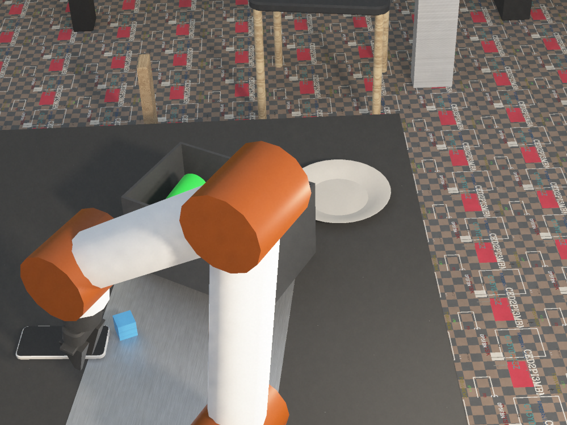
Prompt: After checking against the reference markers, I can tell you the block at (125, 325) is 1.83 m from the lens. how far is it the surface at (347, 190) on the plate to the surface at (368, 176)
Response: 0.06 m

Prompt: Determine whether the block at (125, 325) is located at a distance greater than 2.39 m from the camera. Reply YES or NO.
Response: NO

